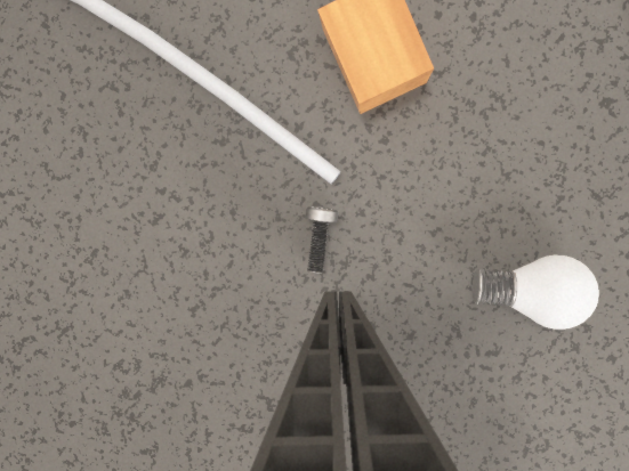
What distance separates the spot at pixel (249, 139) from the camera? 19 cm
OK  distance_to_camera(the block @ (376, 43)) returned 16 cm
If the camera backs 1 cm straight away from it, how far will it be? 17 cm
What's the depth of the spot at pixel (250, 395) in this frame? 19 cm
